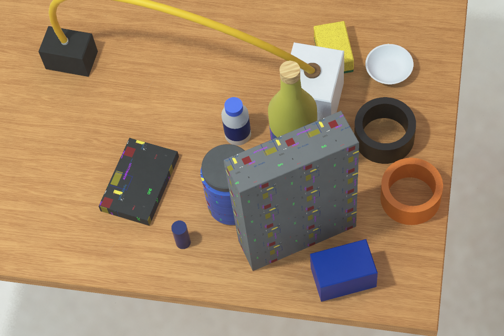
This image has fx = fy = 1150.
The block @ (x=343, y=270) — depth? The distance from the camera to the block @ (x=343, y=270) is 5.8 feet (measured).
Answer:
5.8 feet.
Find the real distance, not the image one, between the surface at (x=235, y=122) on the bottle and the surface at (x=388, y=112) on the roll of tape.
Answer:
0.9 feet.
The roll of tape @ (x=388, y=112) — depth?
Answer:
6.4 feet.
